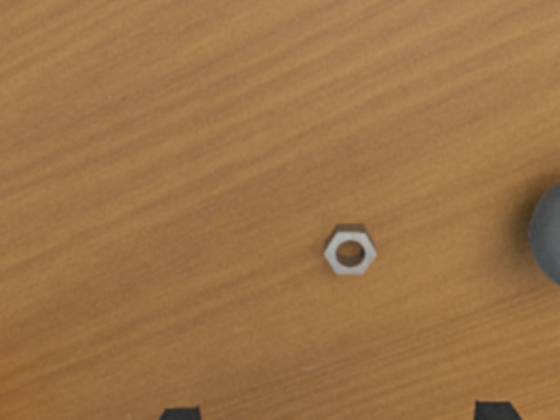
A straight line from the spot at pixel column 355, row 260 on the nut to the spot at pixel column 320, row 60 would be 6.9 centimeters long.
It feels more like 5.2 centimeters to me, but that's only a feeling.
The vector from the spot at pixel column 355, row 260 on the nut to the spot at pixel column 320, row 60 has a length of 6.9 centimeters.
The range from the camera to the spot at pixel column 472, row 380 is 19.7 centimeters.
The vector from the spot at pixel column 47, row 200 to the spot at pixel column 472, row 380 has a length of 17.6 centimeters.
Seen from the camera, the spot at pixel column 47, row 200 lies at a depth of 18.4 centimeters.
